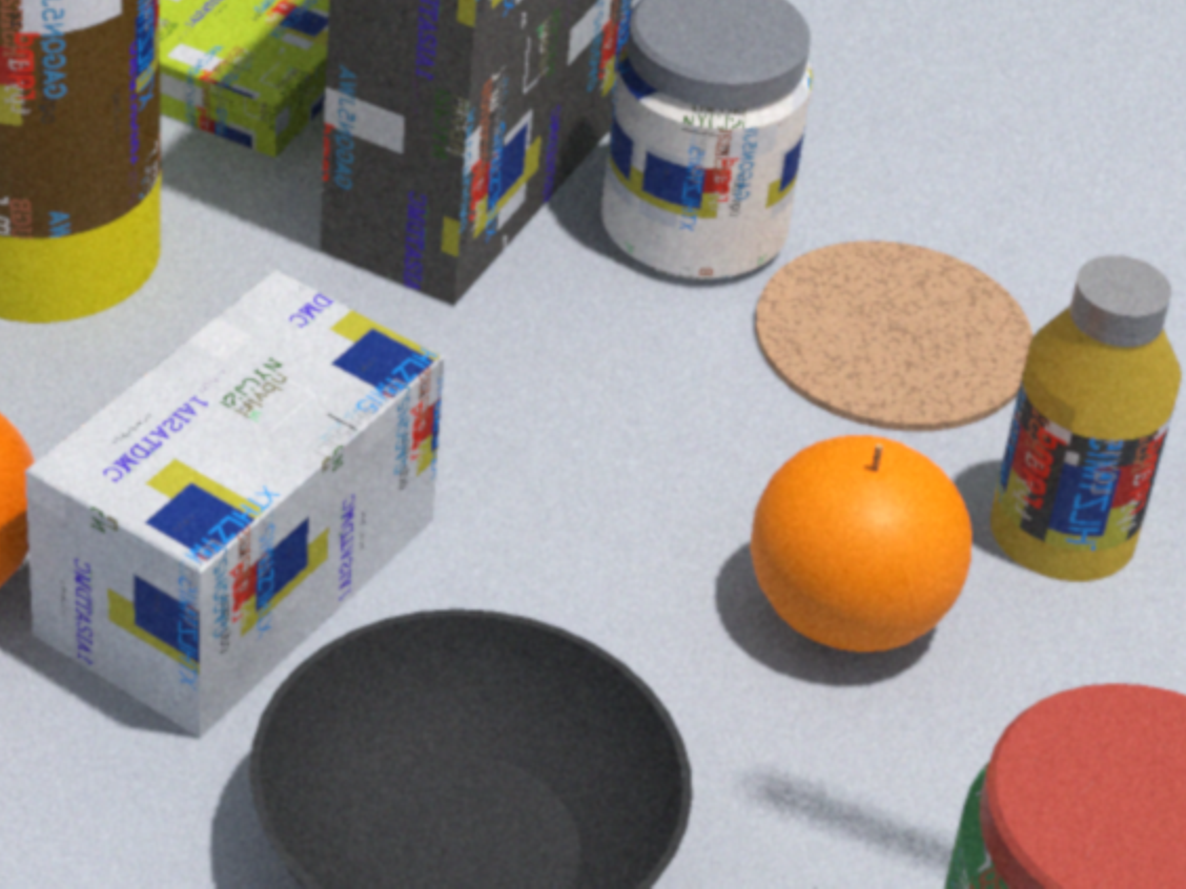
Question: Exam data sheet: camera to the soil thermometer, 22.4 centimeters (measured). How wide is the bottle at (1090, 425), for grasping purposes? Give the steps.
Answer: Depth ≈ 101.3 cm
Edge pixels: (1016, 398), (1167, 436)
Size in the image = √((1167 − 1016)² + (436 − 398)²) = 156 px
Focal length ≈ 3110 px
True size = depth × size in the image / focal length = 101.3 × 156 / 3110 = 5.1 cm
